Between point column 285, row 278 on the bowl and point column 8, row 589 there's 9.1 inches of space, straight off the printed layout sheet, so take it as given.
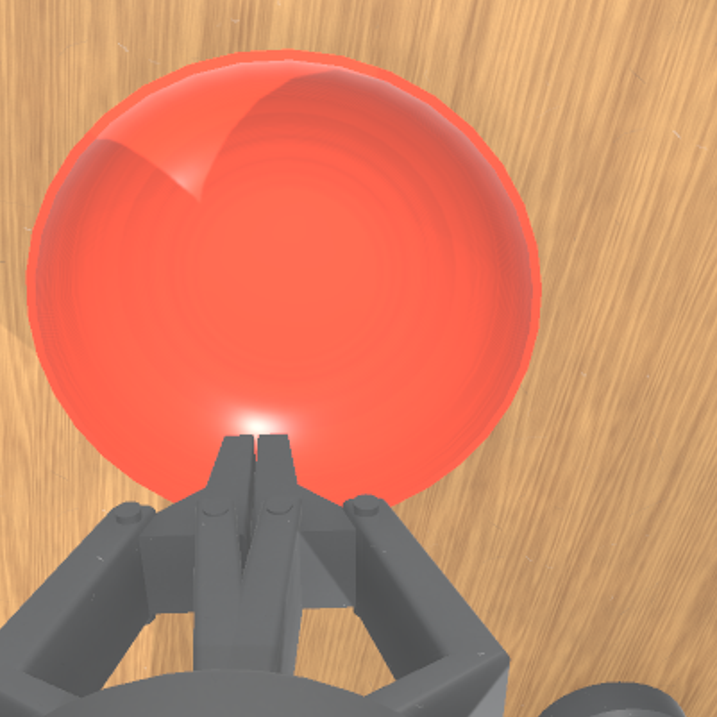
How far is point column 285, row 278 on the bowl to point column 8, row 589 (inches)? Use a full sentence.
The vector from point column 285, row 278 on the bowl to point column 8, row 589 has a length of 9.1 inches.
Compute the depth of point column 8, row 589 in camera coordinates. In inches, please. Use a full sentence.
The distance from the camera to point column 8, row 589 is 15.1 inches.
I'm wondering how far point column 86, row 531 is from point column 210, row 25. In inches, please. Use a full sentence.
The distance from point column 210, row 25 to point column 86, row 531 is 9.8 inches.
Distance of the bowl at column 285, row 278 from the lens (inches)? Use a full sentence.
Along the camera's viewing axis, the bowl at column 285, row 278 is 12.3 inches out.
